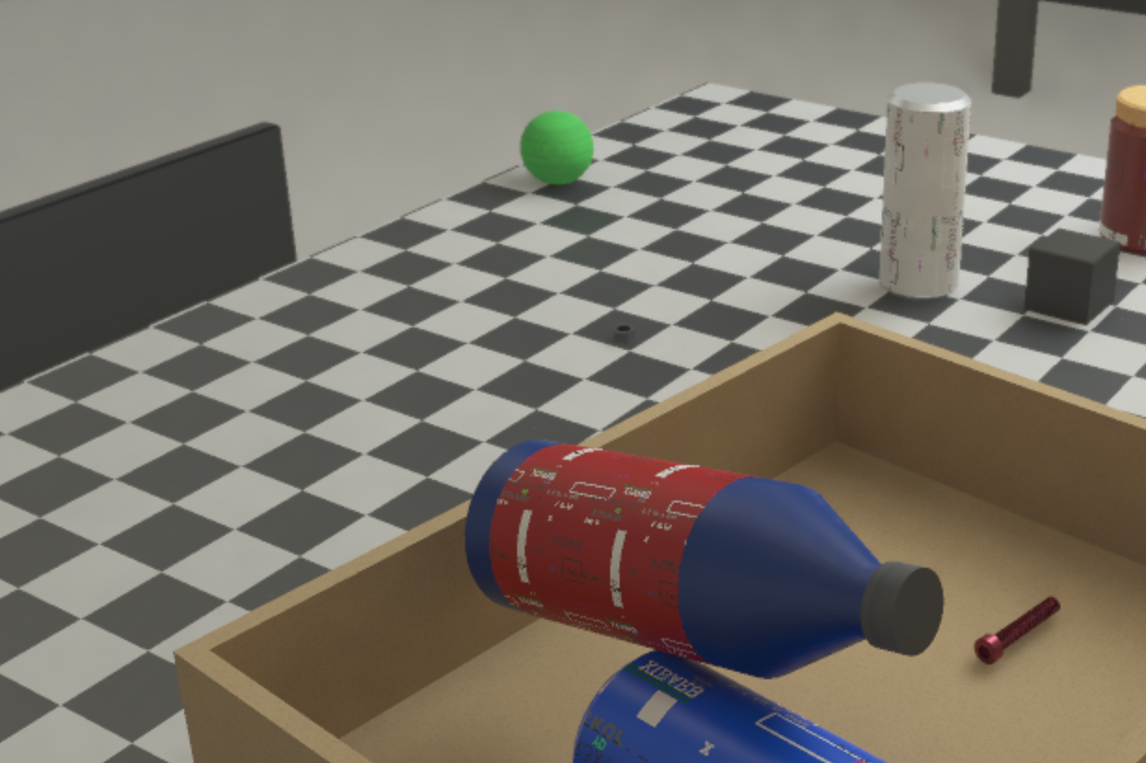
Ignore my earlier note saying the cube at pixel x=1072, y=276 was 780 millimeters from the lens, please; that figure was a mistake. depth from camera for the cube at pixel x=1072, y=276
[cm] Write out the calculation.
Physical size ≈ 5.8 cm
Edge pixels: (1027, 266), (1115, 286)
Apparent size = √((1115 - 1027)² + (286 - 266)²) = 90 px
Focal length ≈ 1630 px
Distance from the camera = focal length × physical size / apparent size = 1630 × 5.8 / 90 = 105.0 cm
